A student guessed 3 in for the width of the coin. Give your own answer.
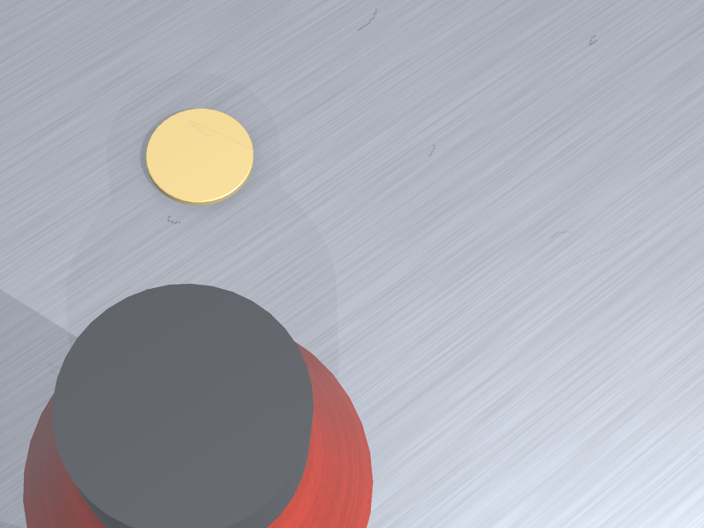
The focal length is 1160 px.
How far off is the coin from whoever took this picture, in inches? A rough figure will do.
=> 11
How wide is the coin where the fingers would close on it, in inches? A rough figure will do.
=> 1
